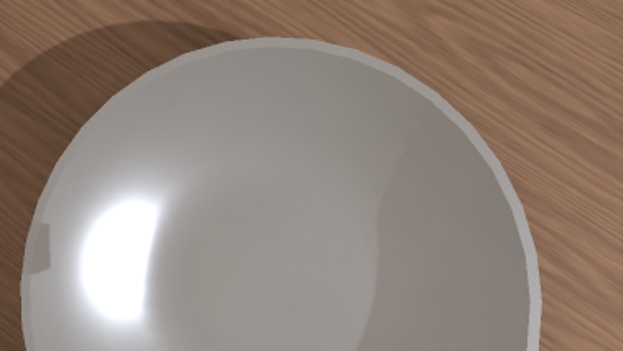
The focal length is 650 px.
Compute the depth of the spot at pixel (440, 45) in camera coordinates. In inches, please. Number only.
9.1

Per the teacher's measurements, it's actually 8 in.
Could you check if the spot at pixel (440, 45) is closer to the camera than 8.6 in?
Yes.

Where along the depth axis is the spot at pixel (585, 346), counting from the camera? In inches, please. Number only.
7.6

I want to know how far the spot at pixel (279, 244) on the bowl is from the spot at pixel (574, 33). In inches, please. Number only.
4.2

